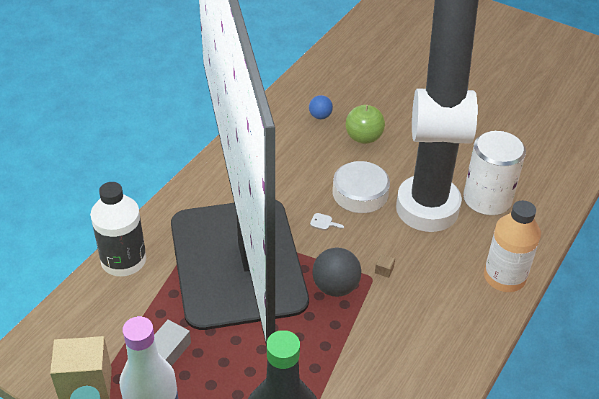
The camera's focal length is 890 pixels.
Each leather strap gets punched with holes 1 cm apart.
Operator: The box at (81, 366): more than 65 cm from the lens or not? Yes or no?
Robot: Yes
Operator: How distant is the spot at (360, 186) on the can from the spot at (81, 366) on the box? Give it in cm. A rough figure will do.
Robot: 49 cm
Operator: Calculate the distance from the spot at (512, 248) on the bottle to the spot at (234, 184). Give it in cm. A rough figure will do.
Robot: 38 cm
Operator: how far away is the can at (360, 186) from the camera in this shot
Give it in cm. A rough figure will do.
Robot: 132 cm
